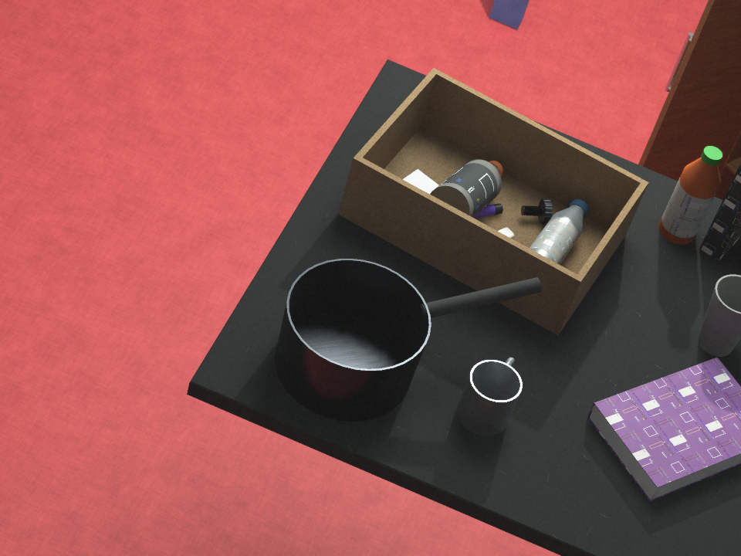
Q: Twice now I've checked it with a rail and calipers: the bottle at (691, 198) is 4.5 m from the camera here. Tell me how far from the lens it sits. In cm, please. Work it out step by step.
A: Depth = 450.0 cm (your figure)
There's nothing to calculate: the depth is 450.0 cm.
